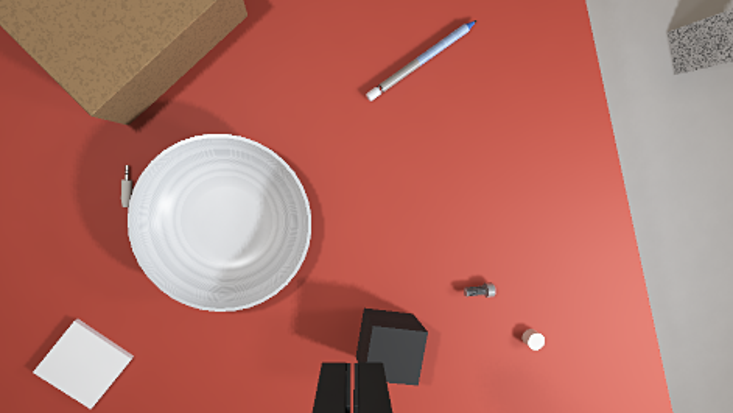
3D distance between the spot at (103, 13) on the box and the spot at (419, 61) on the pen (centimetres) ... 27
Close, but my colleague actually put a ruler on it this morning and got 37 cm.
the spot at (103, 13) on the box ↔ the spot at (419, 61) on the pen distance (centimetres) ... 37
